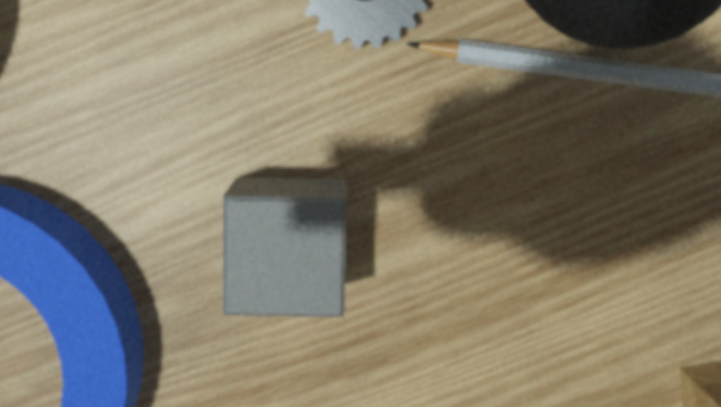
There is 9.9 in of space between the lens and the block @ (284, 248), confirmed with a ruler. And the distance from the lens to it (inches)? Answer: 9.9 in.
